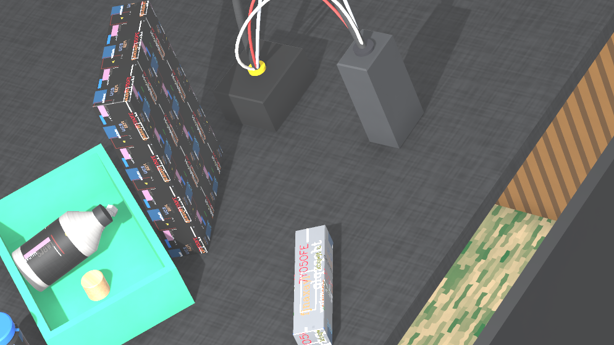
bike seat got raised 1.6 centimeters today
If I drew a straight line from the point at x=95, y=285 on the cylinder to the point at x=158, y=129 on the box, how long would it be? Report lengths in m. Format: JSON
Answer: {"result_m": 0.25}
